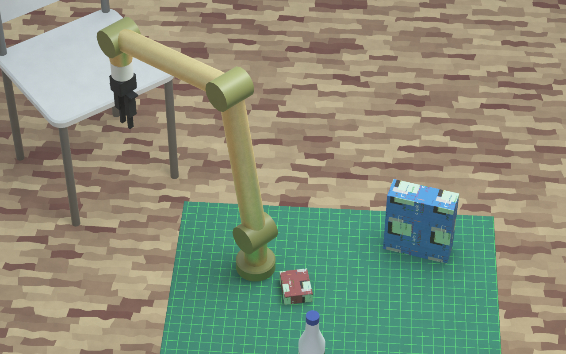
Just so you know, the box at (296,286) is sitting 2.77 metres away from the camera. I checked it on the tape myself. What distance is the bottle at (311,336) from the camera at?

2.53 metres

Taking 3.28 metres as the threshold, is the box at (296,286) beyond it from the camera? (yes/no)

No

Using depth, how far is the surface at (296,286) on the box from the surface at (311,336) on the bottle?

0.25 metres

